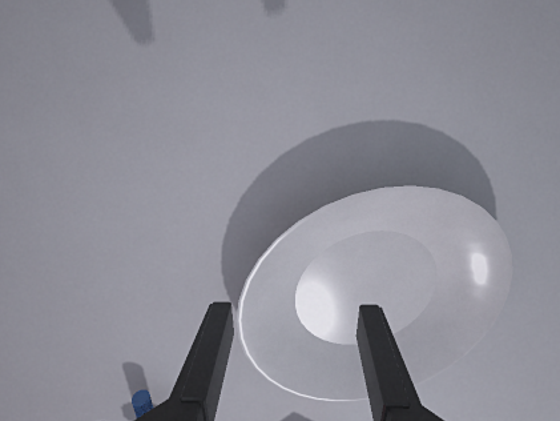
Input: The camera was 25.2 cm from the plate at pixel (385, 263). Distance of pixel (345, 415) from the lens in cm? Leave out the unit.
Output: 34.8
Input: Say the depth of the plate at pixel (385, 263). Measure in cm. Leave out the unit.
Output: 25.2
